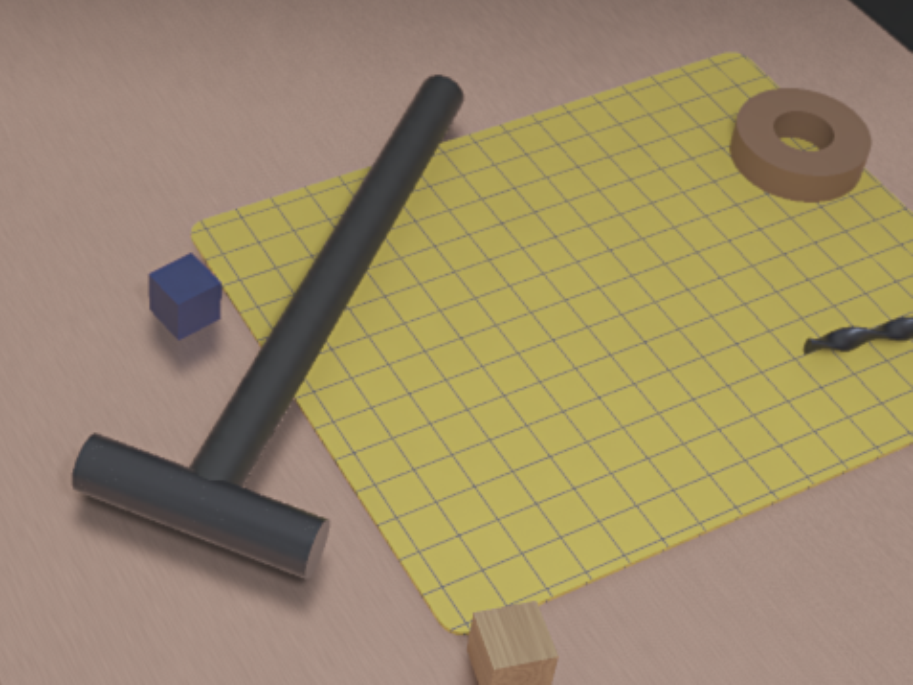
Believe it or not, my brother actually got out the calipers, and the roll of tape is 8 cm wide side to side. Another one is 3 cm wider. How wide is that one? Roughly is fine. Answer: 11 cm
